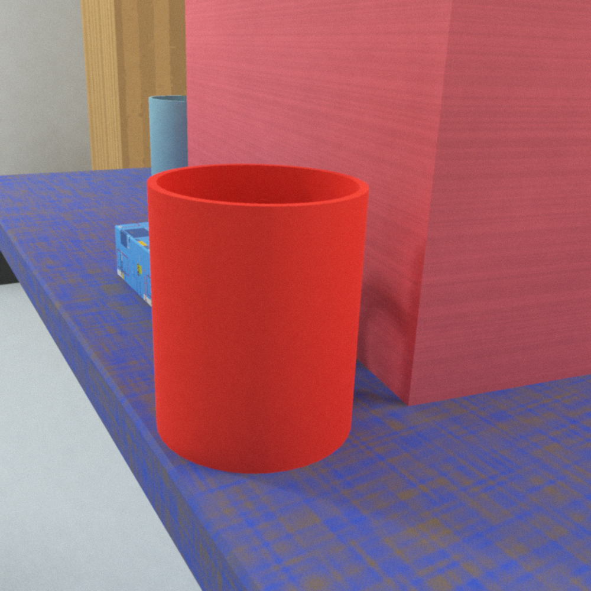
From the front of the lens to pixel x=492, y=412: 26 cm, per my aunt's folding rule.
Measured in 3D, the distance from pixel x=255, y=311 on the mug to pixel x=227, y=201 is 7 cm.
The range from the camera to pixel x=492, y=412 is 26 cm.
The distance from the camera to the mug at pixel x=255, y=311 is 19.7 cm.
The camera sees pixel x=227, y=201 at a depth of 25.3 cm.
